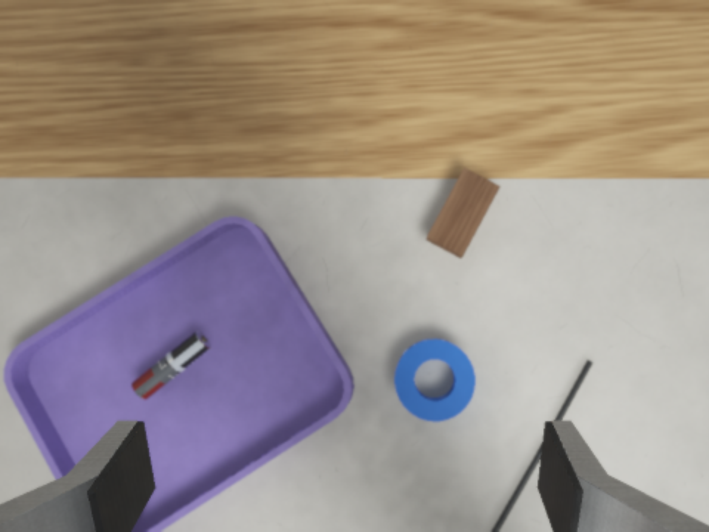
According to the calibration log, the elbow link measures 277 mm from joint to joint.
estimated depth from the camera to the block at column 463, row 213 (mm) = 432
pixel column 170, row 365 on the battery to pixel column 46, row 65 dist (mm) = 292
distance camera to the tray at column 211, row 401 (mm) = 455
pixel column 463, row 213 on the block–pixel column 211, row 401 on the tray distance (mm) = 255
